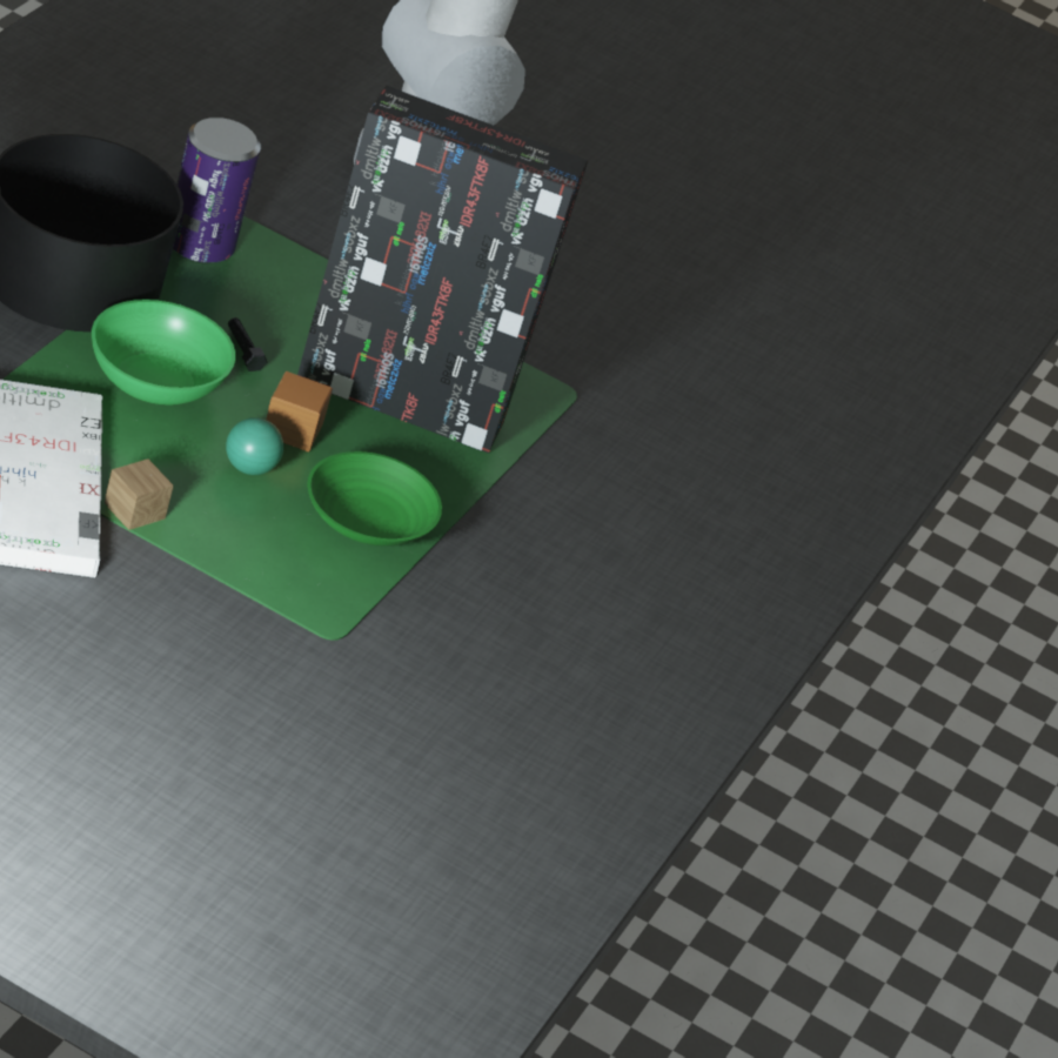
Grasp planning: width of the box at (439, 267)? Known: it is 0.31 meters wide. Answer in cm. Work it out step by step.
Actual span = 31.0 cm, as given
No estimate is needed, so the answer is 31.0 cm.
